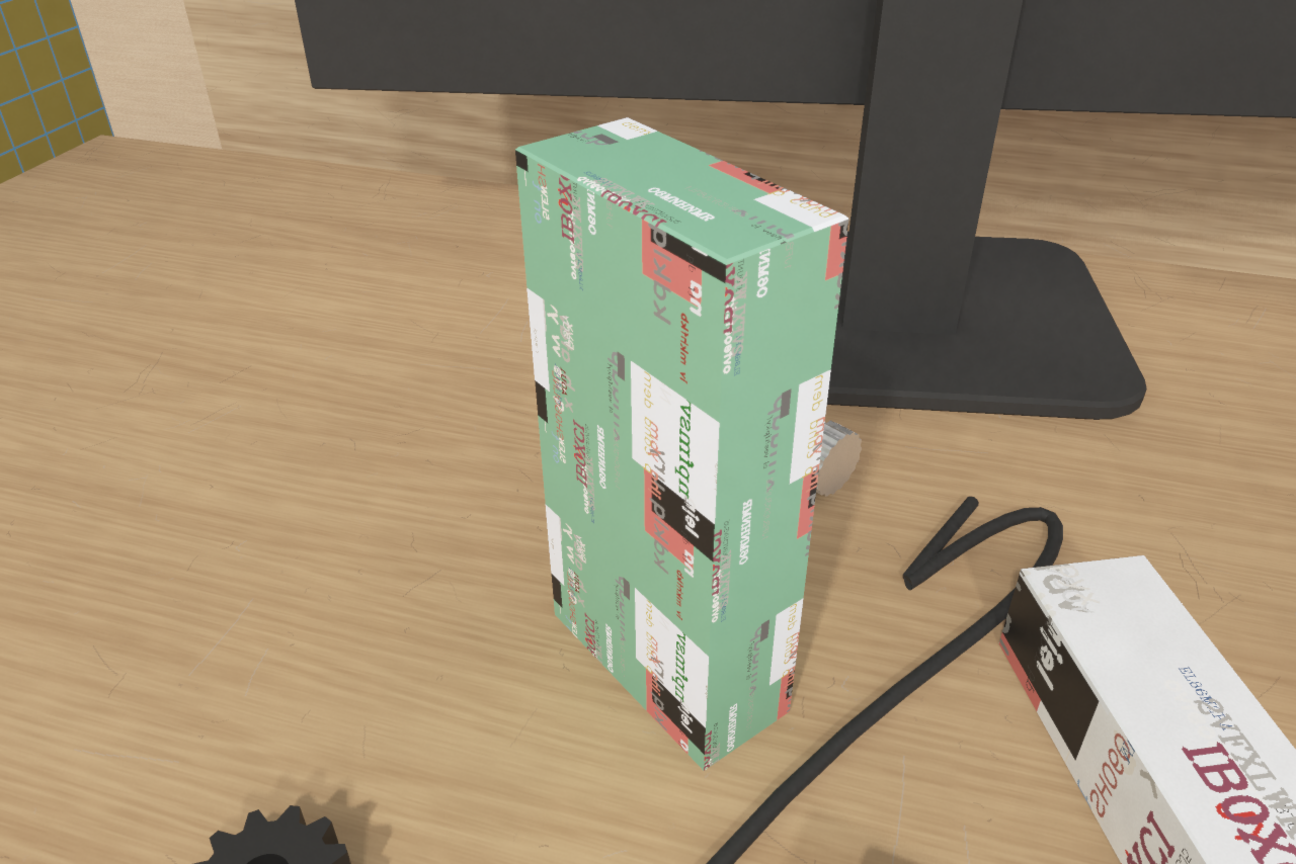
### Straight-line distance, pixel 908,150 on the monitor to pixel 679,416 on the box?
It comes to 26 centimetres.

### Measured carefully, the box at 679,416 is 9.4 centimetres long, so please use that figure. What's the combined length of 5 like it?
That would be 47 centimetres.

